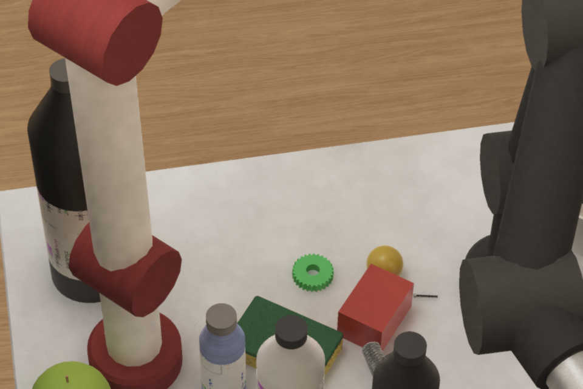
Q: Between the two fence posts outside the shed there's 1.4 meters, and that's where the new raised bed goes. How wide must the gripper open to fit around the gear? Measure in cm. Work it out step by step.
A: Depth ≈ 178.8 cm
Endpoints: (292, 272), (333, 272)
Size in pixels = 333 − 292 = 41 px
Focal length ≈ 1670 px
Physical size = depth × size in pixels ÷ focal length = 178.8 × 41 ÷ 1670 = 4.4 cm
